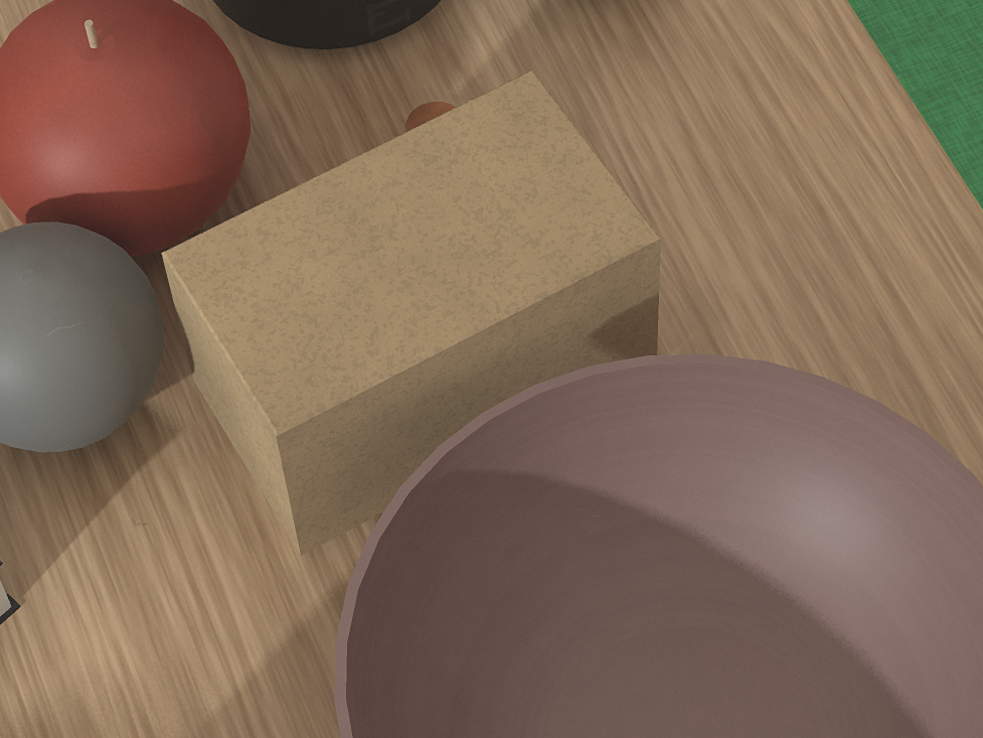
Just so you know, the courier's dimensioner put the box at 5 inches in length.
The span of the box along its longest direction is 5 inches.
